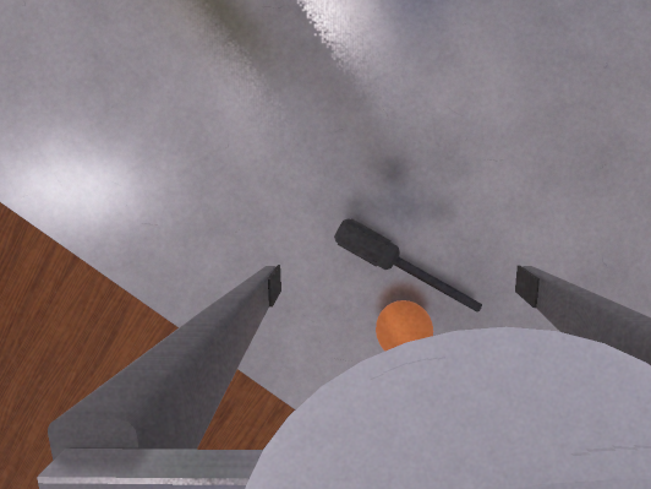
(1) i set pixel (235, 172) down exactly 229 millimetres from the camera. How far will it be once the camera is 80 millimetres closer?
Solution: 149 millimetres.
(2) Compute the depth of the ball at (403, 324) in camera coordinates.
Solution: Around 196 millimetres.
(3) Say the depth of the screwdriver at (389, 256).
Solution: Around 204 millimetres.
